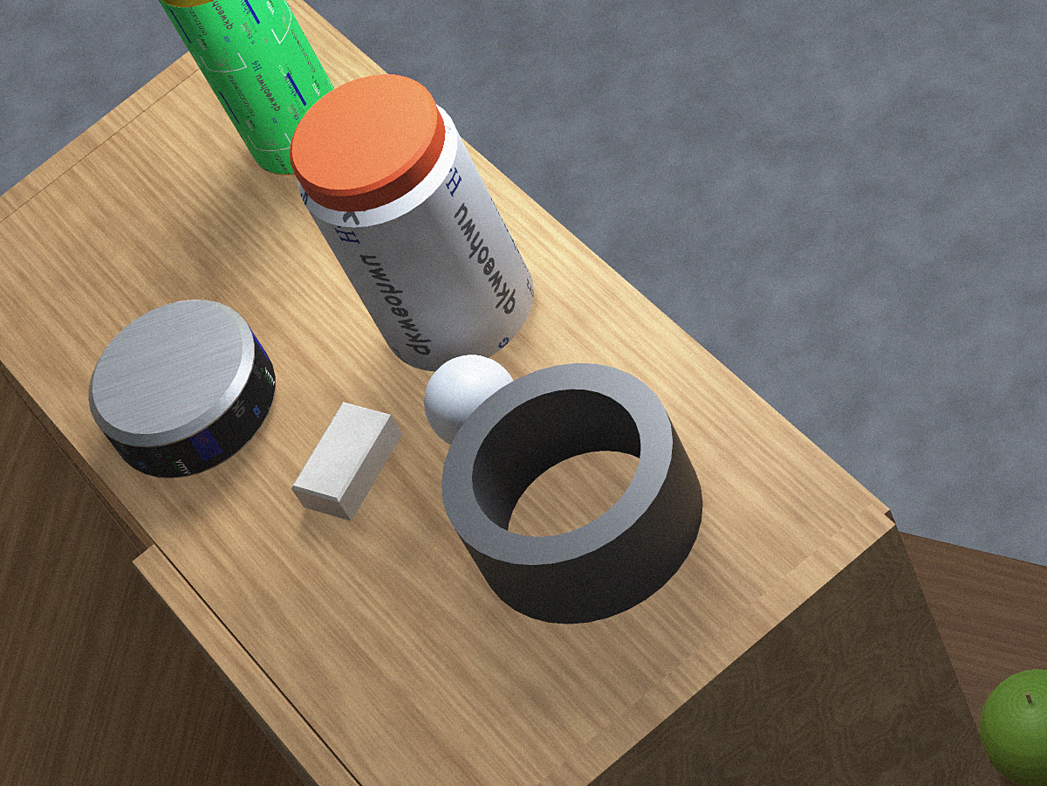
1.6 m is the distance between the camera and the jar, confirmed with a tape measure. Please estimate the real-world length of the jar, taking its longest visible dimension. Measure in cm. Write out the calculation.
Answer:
Distance = 160.0 cm (as stated)
Edge pixels: (338, 86), (478, 354)
Apparent span = sqrt((478 - 338)^2 + (354 - 86)^2) = 302 px
Focal length: about 2880 px
Actual span = distance * apparent span / focal length = 160.0 * 302 / 2880 = 16.8 cm
